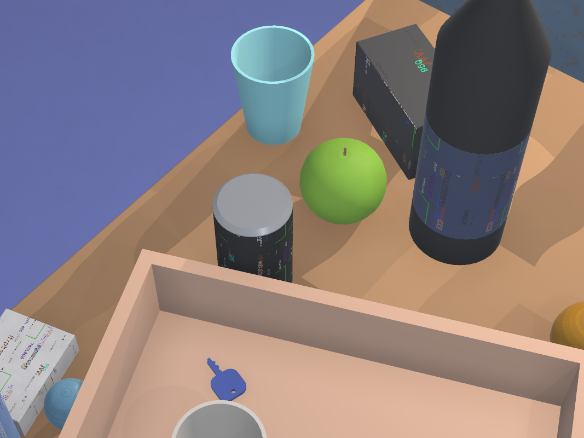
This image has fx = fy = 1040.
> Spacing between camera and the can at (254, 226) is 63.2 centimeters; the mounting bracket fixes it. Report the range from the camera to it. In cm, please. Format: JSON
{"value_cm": 63.2}
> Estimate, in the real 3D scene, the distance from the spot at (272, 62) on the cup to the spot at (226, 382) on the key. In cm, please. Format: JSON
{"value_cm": 25.7}
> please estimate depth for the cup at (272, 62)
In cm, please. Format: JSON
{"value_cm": 78.9}
